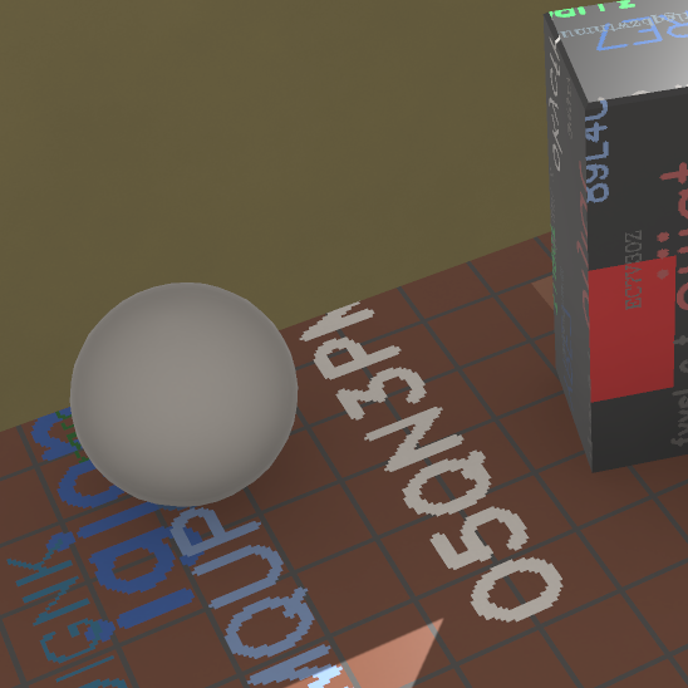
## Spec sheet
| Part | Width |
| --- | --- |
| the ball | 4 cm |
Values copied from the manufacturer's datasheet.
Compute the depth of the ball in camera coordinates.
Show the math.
True span ~ 4.0 cm (as stated)
Opposite edges: (70, 394), (296, 394)
Apparent span = 296 - 70 = 226 px
Focal length ~ 1880 px
Depth = focal length * true span / apparent span = 1880 * 4.0 / 226 = 33.3 cm
